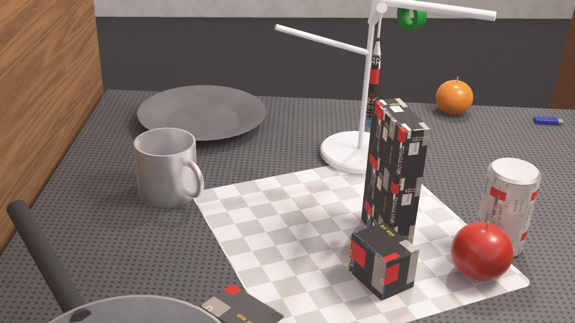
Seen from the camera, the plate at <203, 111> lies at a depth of 126.8 cm.
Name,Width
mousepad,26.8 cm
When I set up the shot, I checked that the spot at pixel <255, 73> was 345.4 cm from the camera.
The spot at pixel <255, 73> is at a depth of 345.4 cm.
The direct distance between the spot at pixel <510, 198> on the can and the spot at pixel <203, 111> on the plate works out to 60.8 cm.
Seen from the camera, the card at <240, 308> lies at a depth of 81.5 cm.
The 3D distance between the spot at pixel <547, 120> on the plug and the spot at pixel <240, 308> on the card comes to 74.6 cm.
